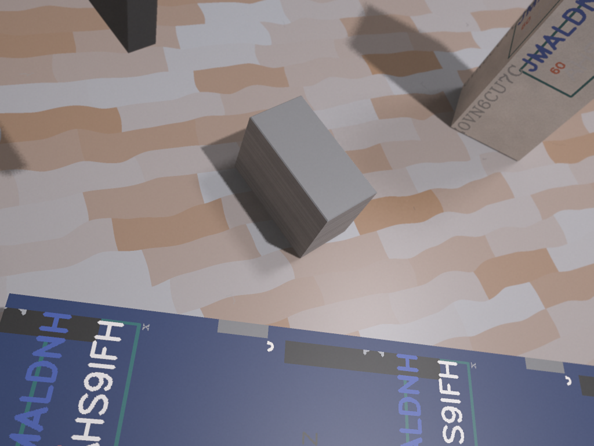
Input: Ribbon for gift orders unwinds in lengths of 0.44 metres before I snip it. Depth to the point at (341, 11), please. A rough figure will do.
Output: 0.33 metres or so.
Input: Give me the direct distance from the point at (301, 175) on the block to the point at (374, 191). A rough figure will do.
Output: It's about 0.03 metres.
